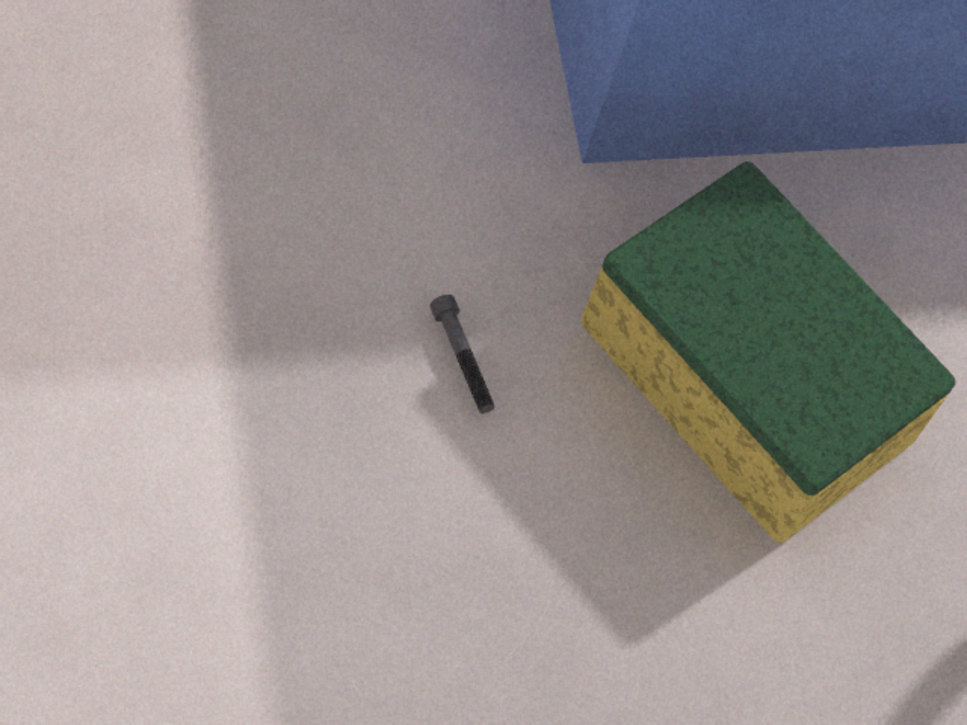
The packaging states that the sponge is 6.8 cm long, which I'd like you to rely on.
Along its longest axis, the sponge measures 6.8 cm.
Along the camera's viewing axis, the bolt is 50.4 cm out.
